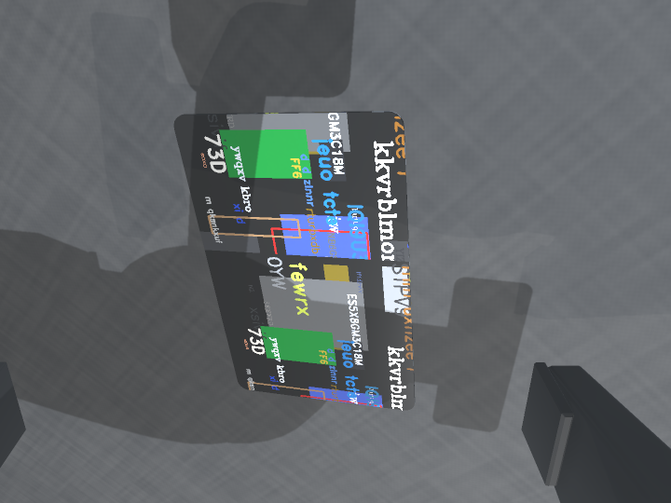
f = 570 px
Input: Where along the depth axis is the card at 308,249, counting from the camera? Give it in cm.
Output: 14.1
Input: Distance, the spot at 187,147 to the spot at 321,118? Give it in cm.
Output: 3.5
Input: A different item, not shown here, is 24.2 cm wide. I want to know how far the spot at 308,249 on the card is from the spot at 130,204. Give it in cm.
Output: 4.9
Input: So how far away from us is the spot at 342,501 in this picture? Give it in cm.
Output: 19.3
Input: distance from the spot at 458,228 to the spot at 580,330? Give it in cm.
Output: 3.8
